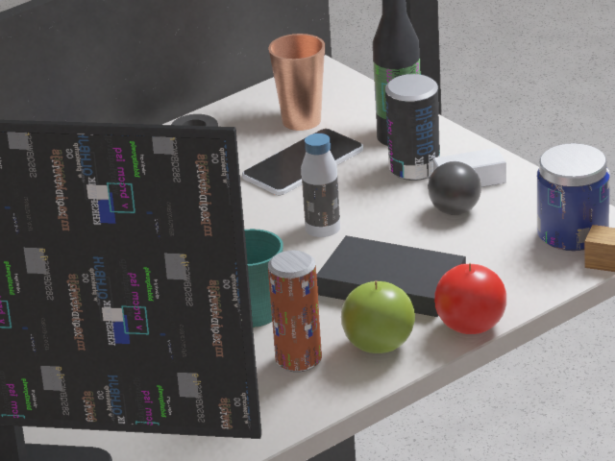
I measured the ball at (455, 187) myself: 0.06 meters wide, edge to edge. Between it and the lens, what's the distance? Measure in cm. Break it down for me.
True size = 6.0 cm (from the question)
Edge pixels: (428, 188), (480, 188)
Size in the image = 480 - 428 = 52 px
Focal length ≈ 2380 px
Depth = focal length * true size / size in the image = 2380 * 6.0 / 52 = 274.6 cm
